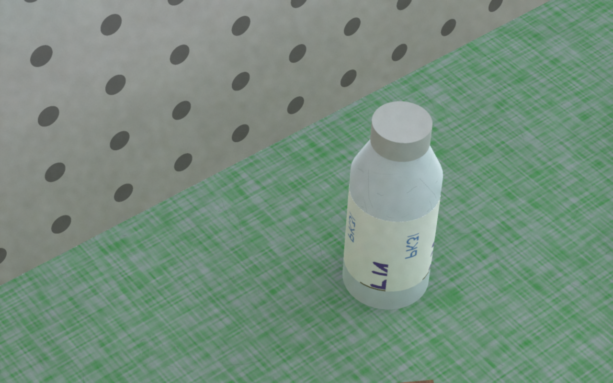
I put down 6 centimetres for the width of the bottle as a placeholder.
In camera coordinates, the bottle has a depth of 78 centimetres.
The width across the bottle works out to 5 centimetres.
